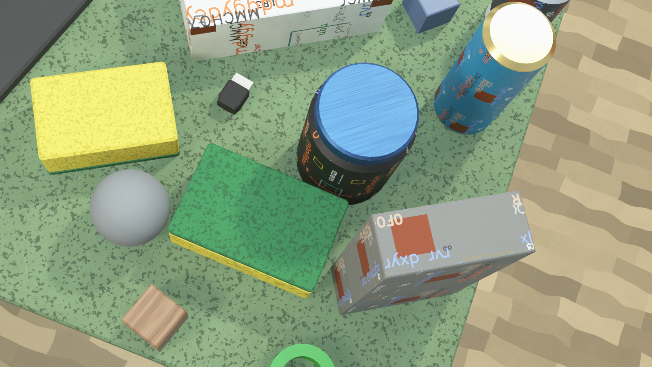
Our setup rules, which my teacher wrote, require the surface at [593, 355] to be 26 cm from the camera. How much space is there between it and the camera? Looks like 139.1 cm.
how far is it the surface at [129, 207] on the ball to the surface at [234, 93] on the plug That's roughly 13.5 cm.
